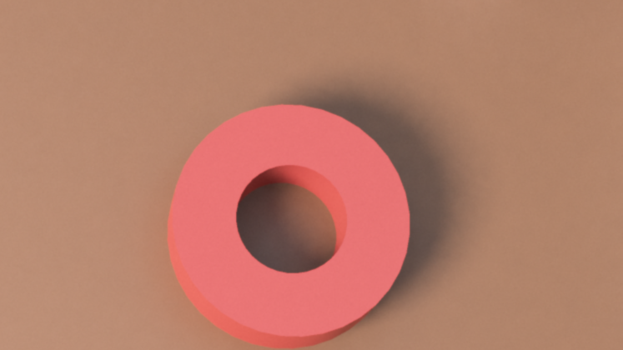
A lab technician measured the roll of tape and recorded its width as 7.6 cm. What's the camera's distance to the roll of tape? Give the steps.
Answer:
Physical span: about 7.6 cm, as given
Edges: (197, 147), (375, 303)
Span in the image = sqrt((375 - 197)^2 + (303 - 147)^2) = 237 px
Focal length: about 1760 px
Depth = focal length * physical span / span in the image = 1760 * 7.6 / 237 = 56.4 cm
